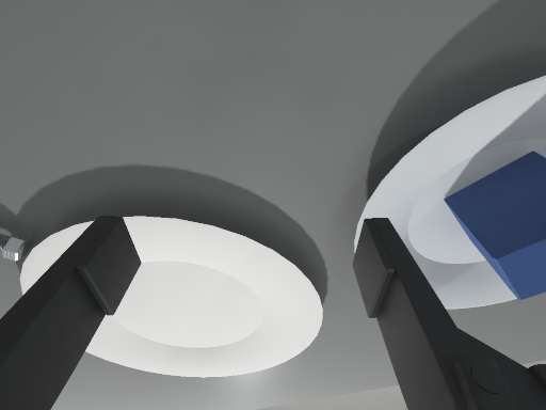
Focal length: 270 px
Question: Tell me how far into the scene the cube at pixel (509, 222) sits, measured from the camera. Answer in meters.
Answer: About 0.13 m.

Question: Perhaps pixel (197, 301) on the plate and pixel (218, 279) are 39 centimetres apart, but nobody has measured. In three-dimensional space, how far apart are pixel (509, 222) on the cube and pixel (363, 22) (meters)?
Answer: About 0.116 m.

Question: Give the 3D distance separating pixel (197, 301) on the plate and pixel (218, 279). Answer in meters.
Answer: About 0.038 m.

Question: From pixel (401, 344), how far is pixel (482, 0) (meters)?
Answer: About 0.134 m.

